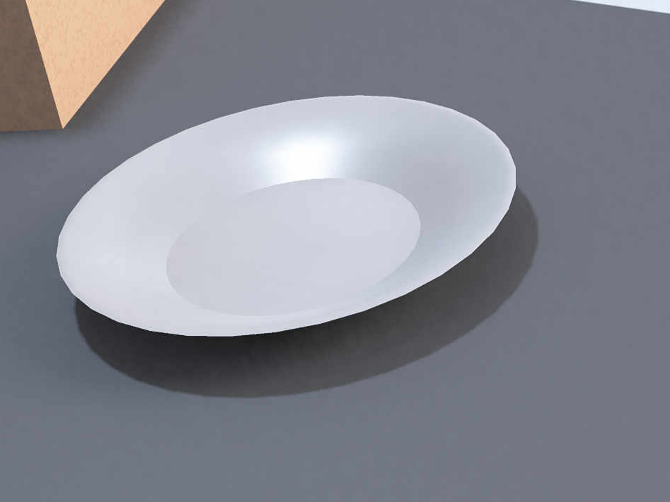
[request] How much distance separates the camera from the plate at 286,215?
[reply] 62 cm
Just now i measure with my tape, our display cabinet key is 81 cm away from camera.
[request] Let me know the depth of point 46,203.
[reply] 67 cm
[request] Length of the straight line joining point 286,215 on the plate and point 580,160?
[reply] 11 cm
